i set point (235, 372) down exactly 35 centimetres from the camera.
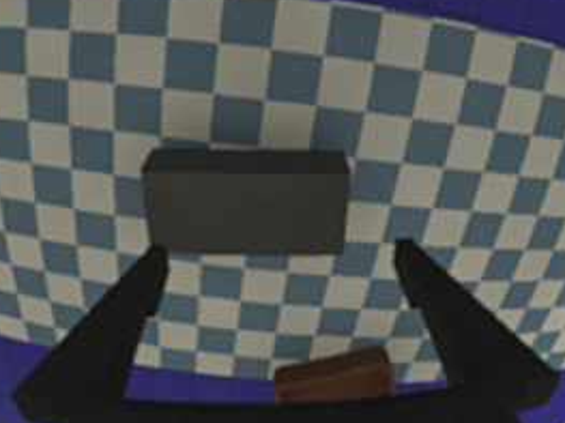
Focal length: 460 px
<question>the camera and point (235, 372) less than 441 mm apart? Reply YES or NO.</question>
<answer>YES</answer>
